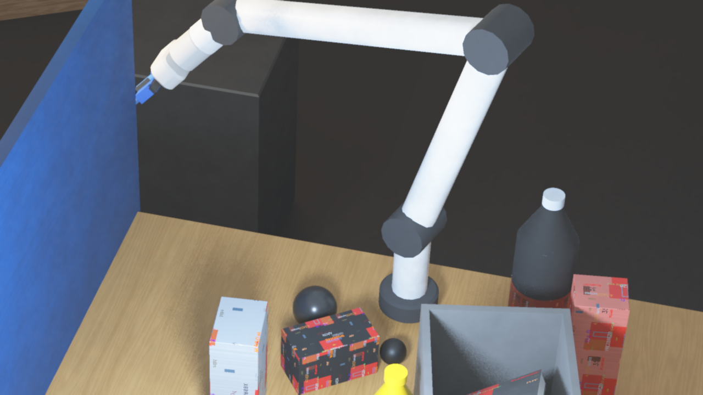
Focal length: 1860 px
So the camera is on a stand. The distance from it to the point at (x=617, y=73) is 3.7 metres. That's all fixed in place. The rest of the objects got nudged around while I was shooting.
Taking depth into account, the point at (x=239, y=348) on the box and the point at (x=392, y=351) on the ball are 0.2 metres apart.
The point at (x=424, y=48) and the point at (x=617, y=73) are 1.8 metres apart.
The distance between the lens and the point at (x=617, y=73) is 3.7 metres.
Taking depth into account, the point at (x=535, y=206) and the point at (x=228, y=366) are 1.5 metres apart.
